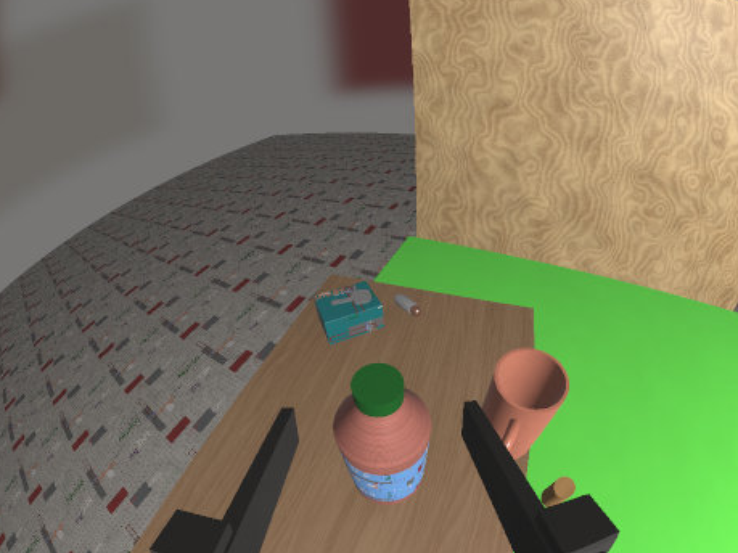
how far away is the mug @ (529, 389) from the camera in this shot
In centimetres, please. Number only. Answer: 27
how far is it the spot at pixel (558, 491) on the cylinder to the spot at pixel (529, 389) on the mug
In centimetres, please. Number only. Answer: 10.6
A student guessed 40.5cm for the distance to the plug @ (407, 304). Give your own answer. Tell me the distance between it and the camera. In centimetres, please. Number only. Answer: 43.8
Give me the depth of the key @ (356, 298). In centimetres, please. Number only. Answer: 41.4
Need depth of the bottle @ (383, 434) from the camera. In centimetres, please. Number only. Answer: 17
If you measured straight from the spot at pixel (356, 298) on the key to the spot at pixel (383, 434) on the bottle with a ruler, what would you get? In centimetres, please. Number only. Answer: 25.3
